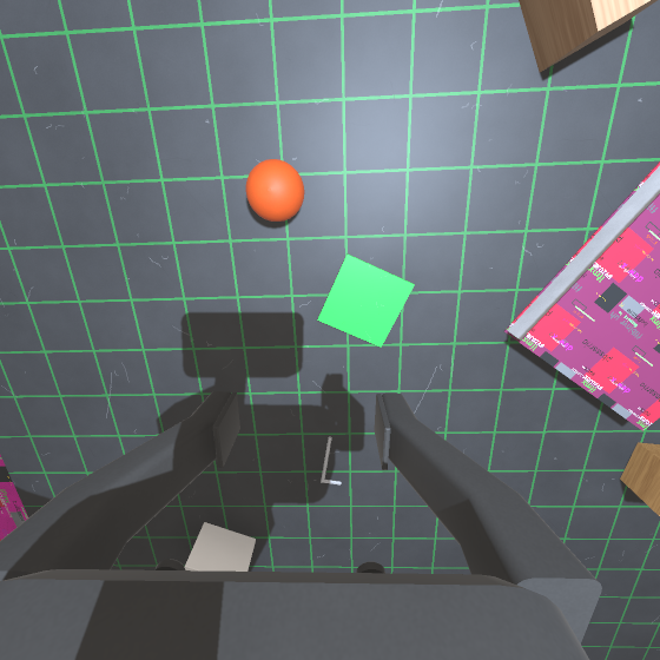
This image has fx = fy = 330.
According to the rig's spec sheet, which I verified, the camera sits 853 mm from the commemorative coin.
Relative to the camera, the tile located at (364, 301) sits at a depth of 268 mm.
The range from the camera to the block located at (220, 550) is 340 mm.
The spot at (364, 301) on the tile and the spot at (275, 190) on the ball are 108 mm apart.
